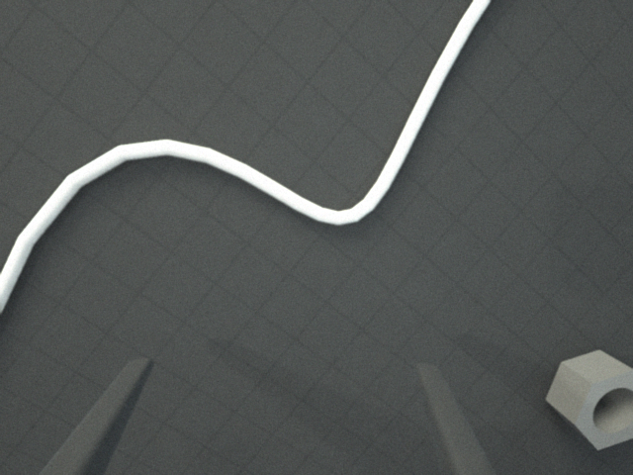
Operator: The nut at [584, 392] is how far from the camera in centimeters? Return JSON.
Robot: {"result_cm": 16}
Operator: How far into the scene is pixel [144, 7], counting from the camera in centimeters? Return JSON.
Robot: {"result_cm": 12.3}
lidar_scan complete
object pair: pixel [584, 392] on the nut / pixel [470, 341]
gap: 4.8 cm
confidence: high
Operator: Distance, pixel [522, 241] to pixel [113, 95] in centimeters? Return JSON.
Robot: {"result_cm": 15.8}
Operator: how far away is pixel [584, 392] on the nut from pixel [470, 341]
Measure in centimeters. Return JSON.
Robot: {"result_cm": 4.8}
